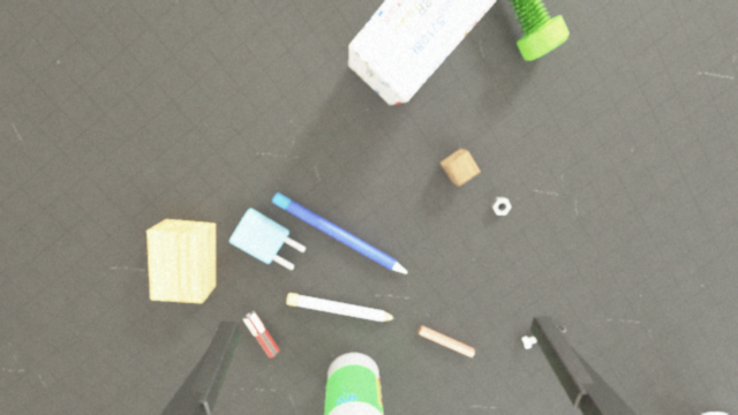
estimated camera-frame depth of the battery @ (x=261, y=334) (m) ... 0.31
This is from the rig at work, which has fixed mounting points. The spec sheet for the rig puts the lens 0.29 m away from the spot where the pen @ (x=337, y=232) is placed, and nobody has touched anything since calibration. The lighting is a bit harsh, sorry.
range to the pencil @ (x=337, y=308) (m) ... 0.31
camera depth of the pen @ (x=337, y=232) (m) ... 0.29
